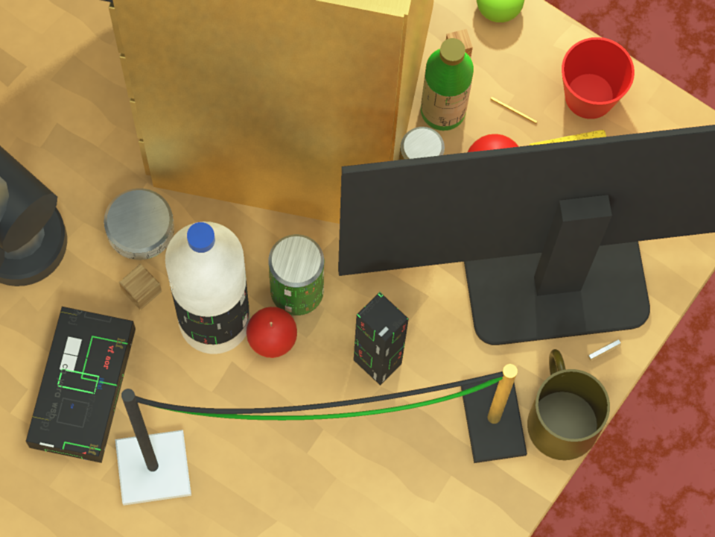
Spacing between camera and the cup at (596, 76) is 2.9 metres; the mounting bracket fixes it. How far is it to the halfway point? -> 1.45 metres
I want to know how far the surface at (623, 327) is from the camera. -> 2.77 metres
